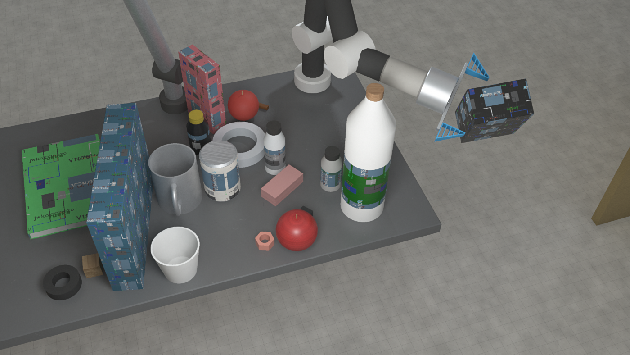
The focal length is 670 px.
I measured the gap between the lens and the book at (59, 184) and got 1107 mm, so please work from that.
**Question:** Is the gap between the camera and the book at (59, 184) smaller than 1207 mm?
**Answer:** Yep.

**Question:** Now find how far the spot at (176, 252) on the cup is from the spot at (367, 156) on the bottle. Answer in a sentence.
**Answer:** Taking depth into account, the spot at (367, 156) on the bottle and the spot at (176, 252) on the cup are 329 mm apart.

